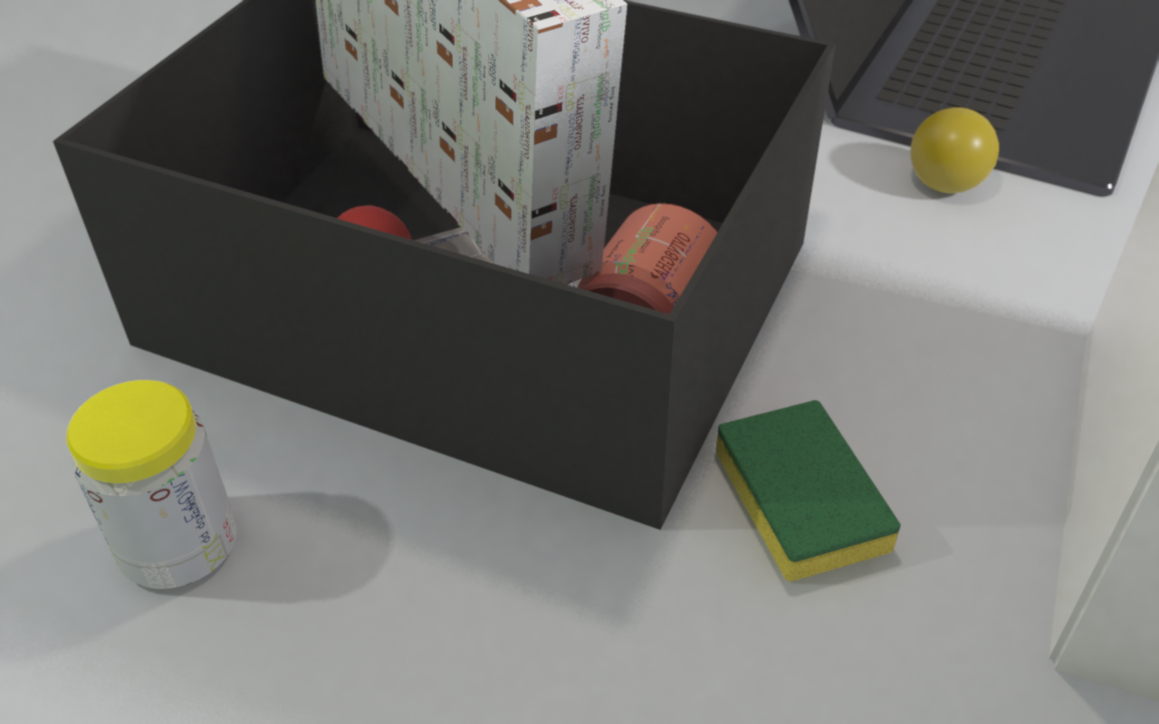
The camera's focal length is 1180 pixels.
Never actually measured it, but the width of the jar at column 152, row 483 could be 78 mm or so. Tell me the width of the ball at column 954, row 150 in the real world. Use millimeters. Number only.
65

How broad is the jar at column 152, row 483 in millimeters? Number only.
68

